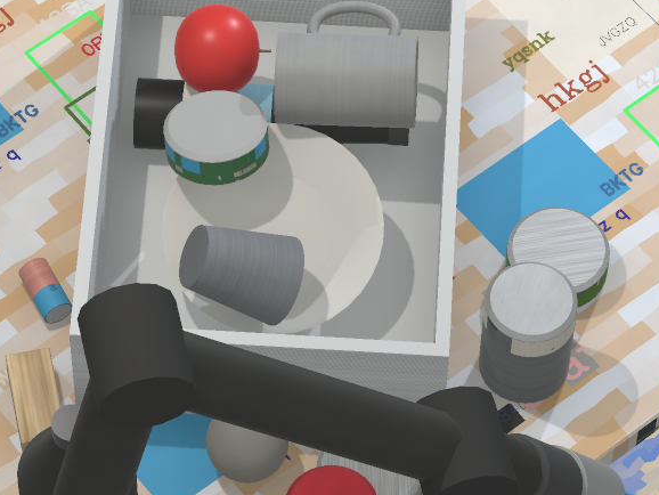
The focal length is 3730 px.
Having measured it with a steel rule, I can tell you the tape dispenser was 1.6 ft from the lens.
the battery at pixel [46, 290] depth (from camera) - 10.1 ft.
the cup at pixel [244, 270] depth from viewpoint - 9.8 ft.
